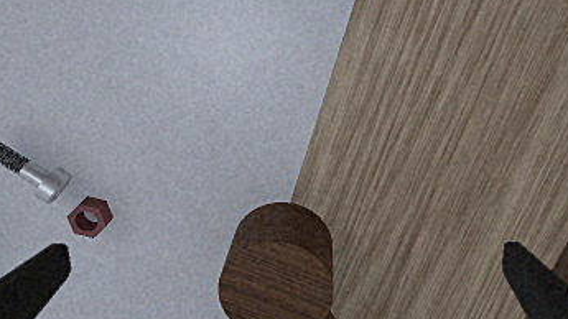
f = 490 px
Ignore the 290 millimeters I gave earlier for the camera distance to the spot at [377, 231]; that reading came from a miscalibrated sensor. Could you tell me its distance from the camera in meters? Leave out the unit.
0.291

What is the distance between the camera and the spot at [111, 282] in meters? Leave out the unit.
0.317

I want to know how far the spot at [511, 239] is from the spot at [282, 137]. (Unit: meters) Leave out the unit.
0.149

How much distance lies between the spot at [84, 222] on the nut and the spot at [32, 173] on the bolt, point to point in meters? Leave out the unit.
0.041

